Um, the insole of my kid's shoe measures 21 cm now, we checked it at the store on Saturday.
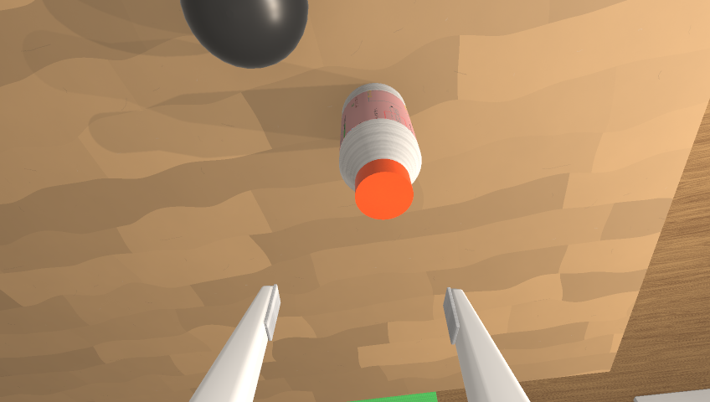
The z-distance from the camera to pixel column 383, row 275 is 37 cm.
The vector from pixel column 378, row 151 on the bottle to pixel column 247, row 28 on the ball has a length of 9 cm.
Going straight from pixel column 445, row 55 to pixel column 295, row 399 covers 51 cm.
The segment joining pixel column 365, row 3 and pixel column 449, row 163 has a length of 14 cm.
